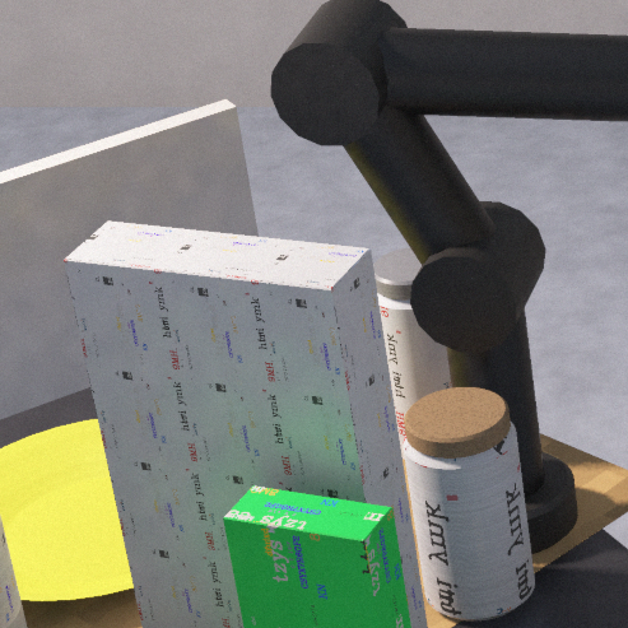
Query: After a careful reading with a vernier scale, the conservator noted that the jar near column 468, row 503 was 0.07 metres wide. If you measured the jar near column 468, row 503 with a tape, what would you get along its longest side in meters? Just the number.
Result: 0.15
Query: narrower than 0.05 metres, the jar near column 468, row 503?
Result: no
